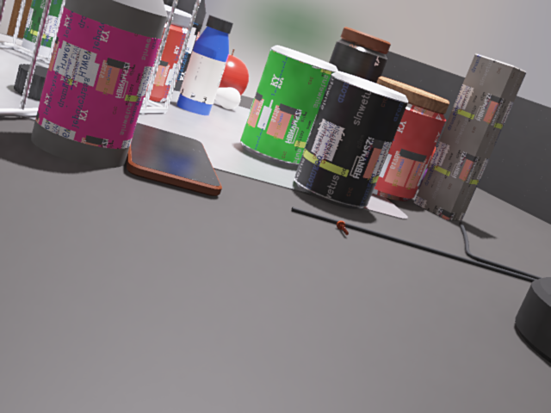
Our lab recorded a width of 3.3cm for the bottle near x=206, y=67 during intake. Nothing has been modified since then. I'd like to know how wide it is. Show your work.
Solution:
Physical span ≈ 3.3 cm (your figure)
No estimate is needed, so the answer is 3.3 cm.
